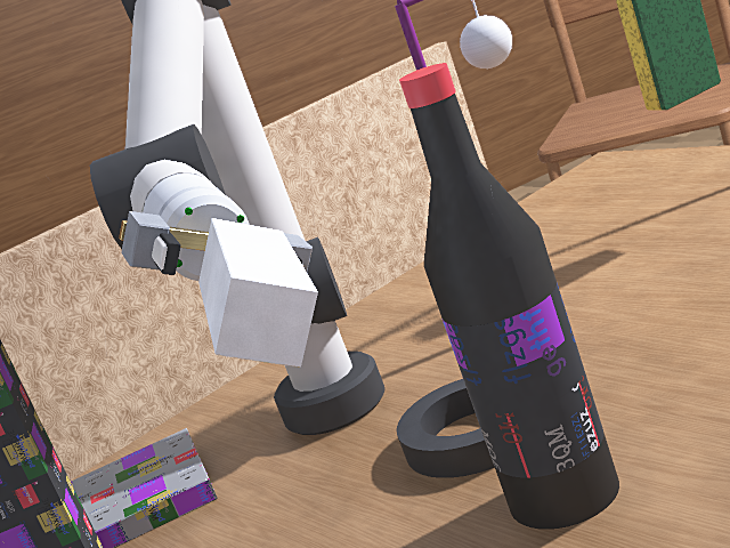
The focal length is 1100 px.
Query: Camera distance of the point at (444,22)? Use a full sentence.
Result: In camera coordinates, the point at (444,22) has a depth of 371.2 centimetres.
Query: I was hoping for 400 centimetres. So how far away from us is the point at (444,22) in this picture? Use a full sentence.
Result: The depth at the point at (444,22) is 371.2 centimetres.
